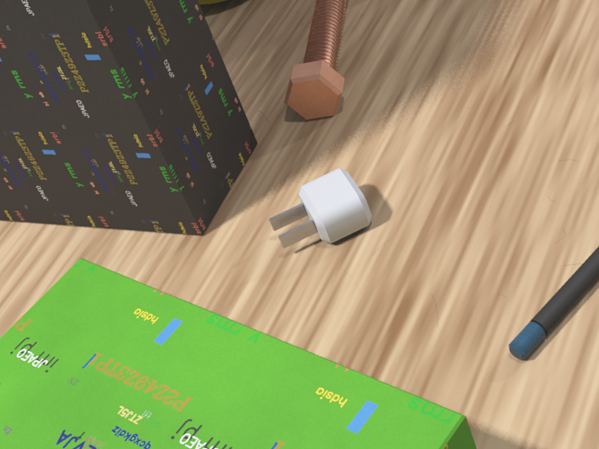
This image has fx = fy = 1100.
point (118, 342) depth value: 39.2 centimetres
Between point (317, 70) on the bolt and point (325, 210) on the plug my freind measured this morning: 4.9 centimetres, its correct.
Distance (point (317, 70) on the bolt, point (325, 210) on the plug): 4.9 centimetres
